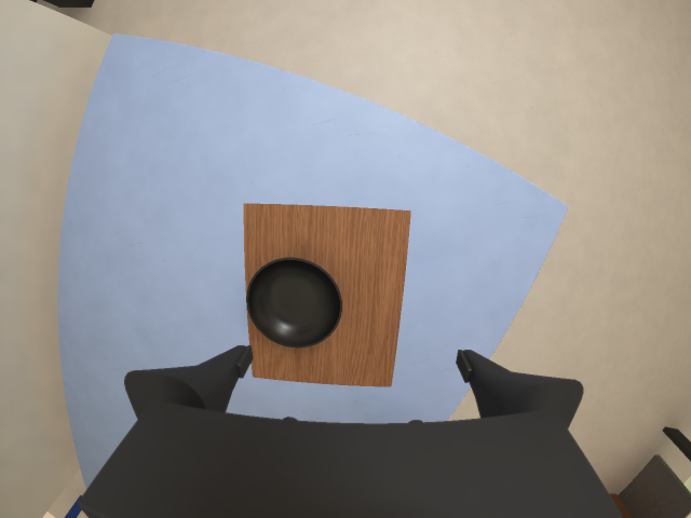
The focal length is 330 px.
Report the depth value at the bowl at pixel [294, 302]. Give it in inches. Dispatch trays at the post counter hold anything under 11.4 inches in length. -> 17.1
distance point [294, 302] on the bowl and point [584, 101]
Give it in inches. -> 47.5
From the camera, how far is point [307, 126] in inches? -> 15
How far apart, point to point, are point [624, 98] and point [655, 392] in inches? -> 63.6
